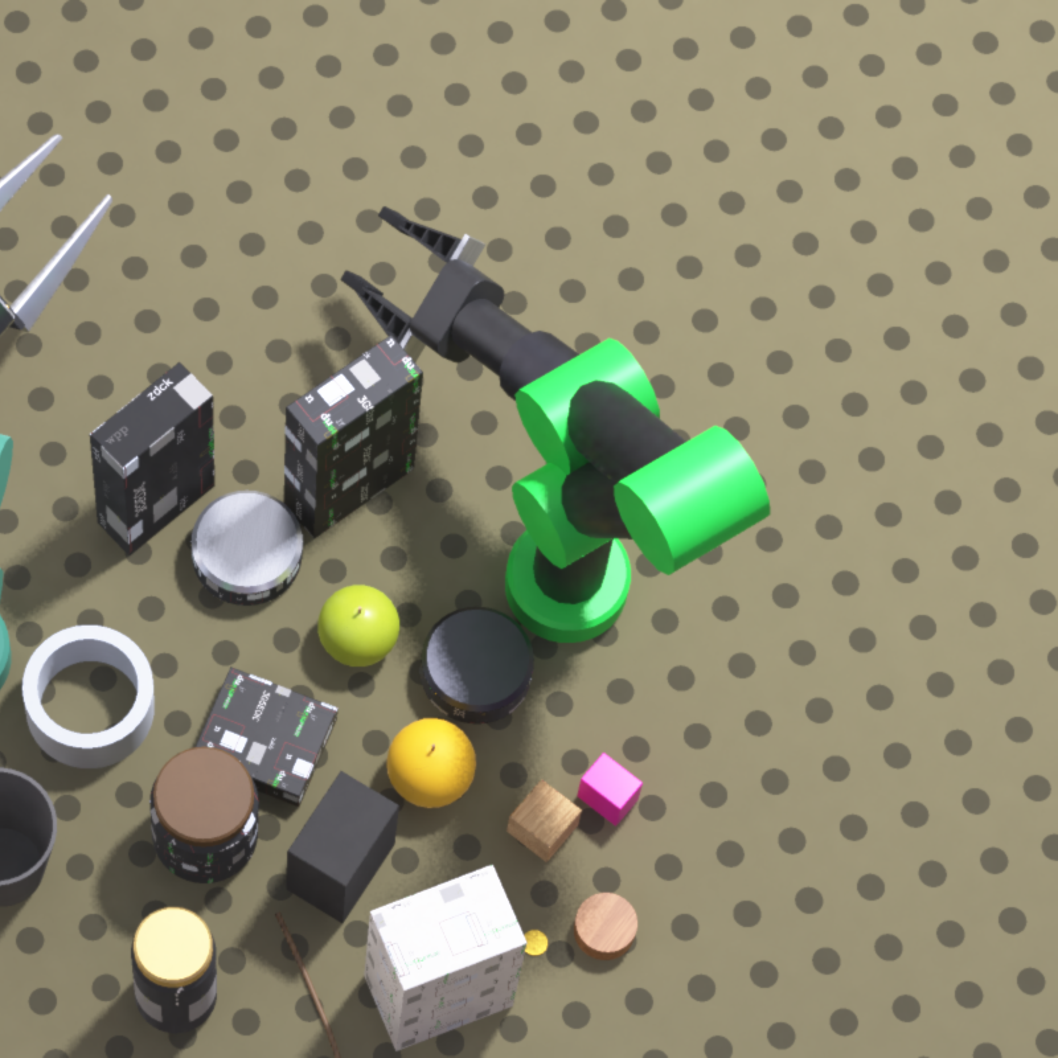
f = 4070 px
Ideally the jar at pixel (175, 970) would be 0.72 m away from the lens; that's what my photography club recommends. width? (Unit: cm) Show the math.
Depth ≈ 288.5 cm
Edge pixels: (132, 970), (216, 970)
Span in the image = 216 - 132 = 84 px
Physical span = depth * span in the image / focal length = 288.5 * 84 / 4070 = 6.0 cm
